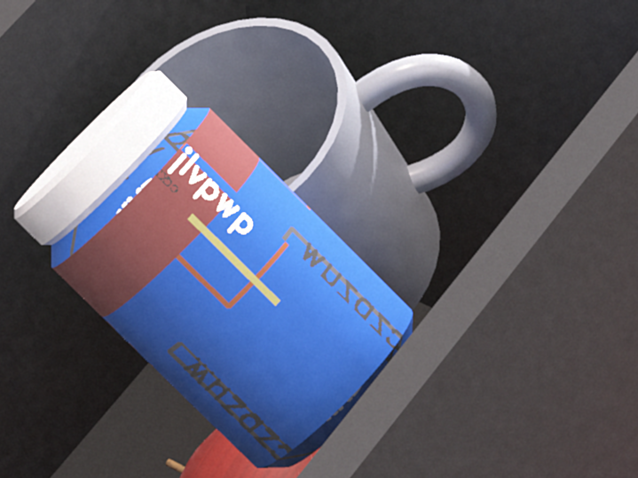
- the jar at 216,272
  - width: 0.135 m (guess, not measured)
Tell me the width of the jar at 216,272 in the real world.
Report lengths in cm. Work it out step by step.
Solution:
Distance ≈ 98.9 cm
Edge pixels: (138, 352), (296, 195)
Span in pixels = sqrt((296 - 138)^2 + (352 - 195)^2) = 223 px
Focal length ≈ 3350 px
Physical span = distance * span in pixels / focal length = 98.9 * 223 / 3350 = 6.6 cm
